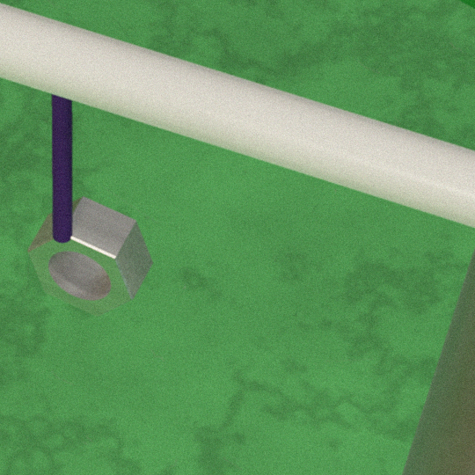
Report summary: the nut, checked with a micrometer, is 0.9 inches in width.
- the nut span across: 0.9 inches
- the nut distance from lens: 31 inches
